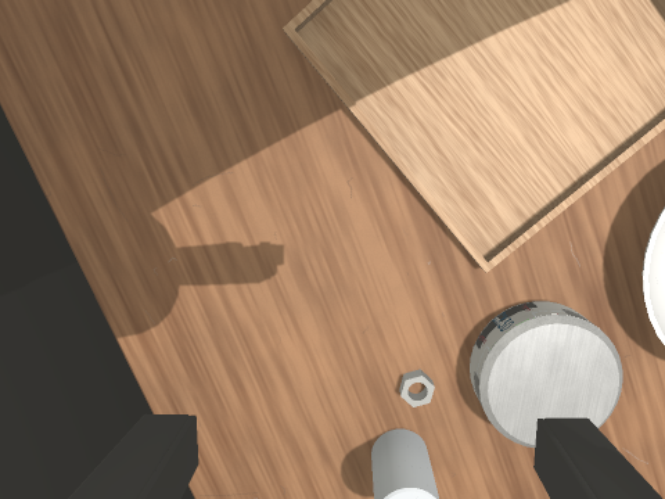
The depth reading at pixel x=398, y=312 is 33.9 centimetres.
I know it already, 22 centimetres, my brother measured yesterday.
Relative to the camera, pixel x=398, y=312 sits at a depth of 22 centimetres.
